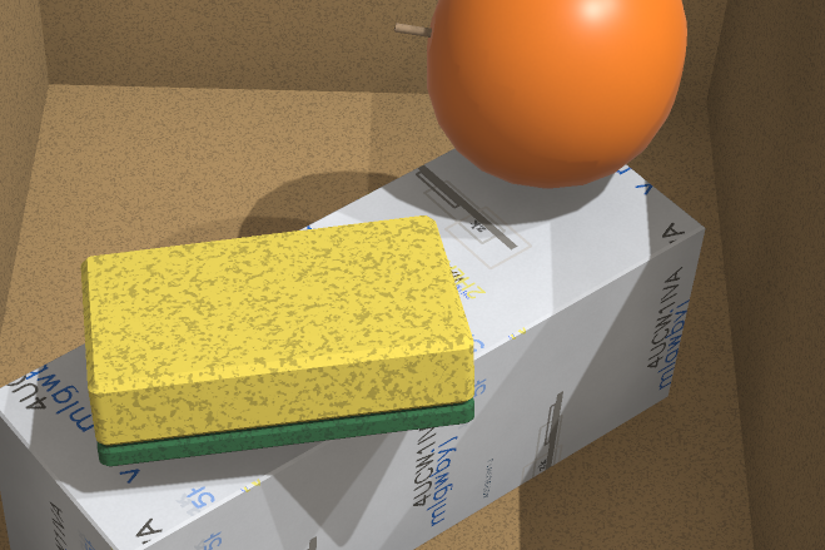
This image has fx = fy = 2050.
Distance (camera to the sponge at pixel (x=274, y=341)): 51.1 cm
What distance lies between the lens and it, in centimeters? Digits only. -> 51.1
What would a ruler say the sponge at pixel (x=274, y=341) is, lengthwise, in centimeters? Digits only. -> 9.5
